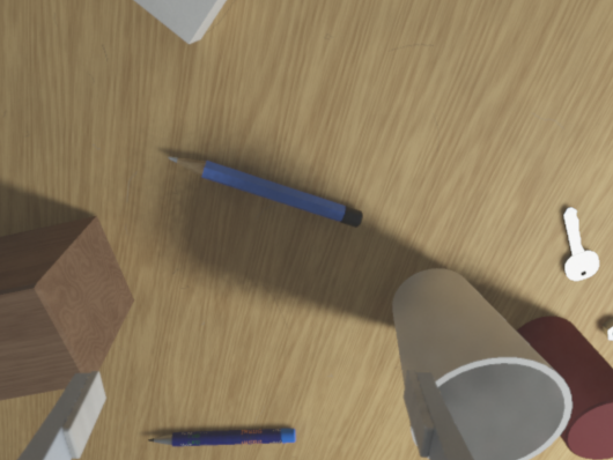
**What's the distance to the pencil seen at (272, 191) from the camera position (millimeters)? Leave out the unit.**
254

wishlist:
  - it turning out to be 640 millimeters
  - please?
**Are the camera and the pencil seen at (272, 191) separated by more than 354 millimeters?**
No

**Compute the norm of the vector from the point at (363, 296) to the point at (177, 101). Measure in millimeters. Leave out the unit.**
158

